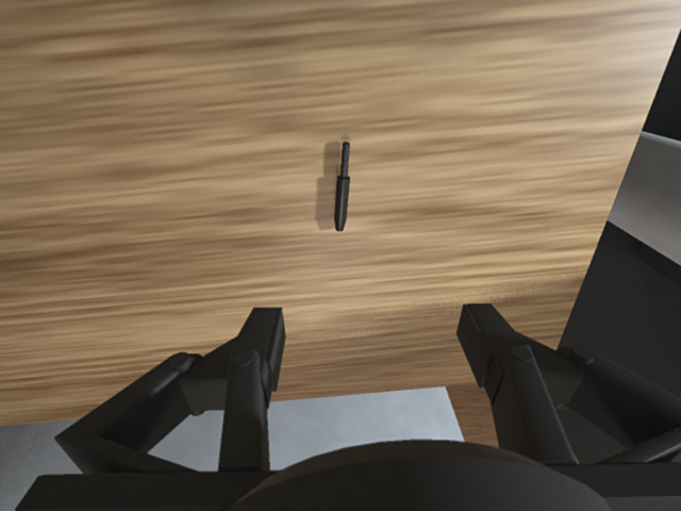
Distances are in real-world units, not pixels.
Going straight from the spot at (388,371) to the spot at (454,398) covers 44.7 inches.
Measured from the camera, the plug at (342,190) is 6.9 inches away.
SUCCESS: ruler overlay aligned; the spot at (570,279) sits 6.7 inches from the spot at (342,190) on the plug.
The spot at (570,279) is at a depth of 8.8 inches.
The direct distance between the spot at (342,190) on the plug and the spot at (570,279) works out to 6.7 inches.
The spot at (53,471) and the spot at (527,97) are 33.3 inches apart.
